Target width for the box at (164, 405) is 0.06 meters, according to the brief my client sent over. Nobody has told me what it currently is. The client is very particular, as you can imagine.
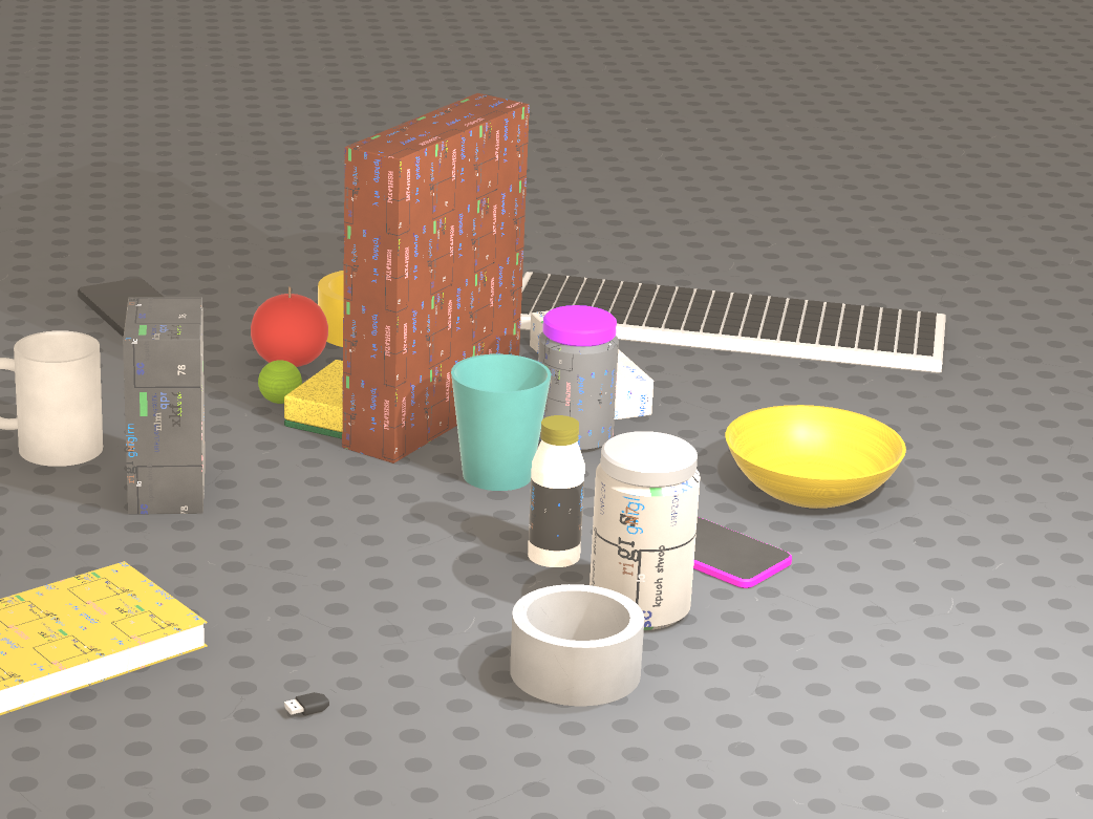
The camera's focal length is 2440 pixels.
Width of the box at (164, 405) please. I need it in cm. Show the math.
Distance from the camera ~ 197.6 cm
Edge pixels: (125, 405), (203, 404)
Size in the image = sqrt((203 - 125)**2 + (405 - 404)**2) = 78 px
Actual size = distance from the camera * size in the image / focal length = 197.6 * 78 / 2440 = 6.3 cm
